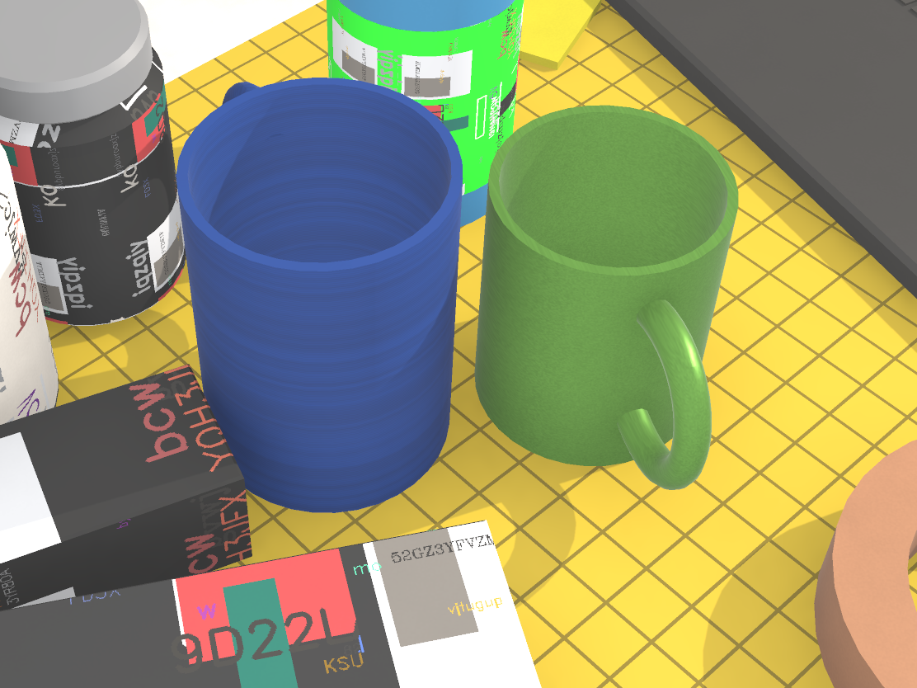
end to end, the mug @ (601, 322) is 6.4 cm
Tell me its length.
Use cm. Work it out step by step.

Actual span = 6.4 cm (as stated)
No estimate is needed, so the answer is 6.4 cm.
